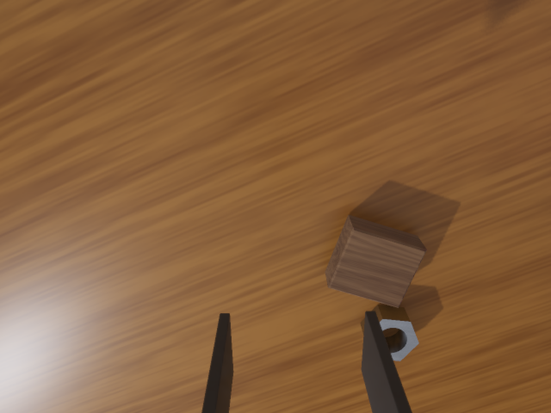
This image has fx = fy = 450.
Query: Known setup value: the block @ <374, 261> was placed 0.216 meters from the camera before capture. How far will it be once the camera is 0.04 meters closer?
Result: It works out to 0.176 meters.
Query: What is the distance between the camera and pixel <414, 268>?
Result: It's 0.217 meters away.
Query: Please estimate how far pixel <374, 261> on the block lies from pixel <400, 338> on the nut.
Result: I get 0.058 meters.
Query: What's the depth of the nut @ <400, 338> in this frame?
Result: 0.246 meters from the camera.
